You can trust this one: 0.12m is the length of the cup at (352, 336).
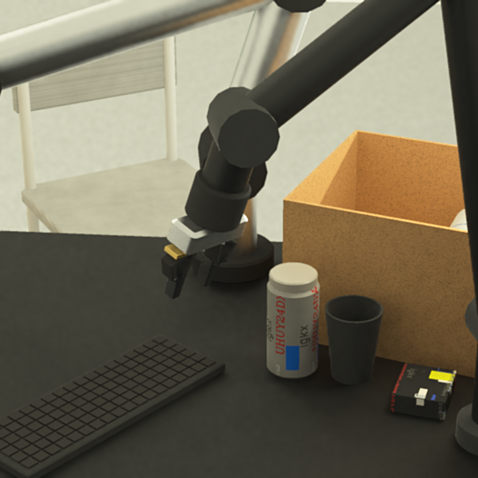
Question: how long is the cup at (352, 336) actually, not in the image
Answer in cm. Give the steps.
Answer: Physical span ≈ 12.0 cm (your figure)
No estimate is needed, so the answer is 12.0 cm.
